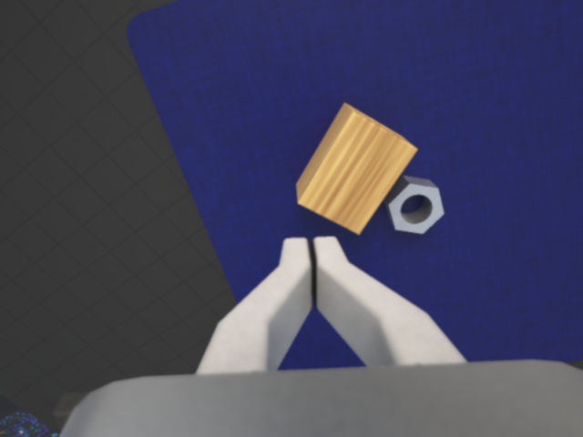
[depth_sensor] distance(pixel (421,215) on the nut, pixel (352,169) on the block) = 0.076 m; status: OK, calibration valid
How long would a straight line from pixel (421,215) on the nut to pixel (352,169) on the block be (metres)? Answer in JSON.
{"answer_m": 0.076}

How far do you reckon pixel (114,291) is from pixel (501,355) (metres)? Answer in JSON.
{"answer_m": 0.332}

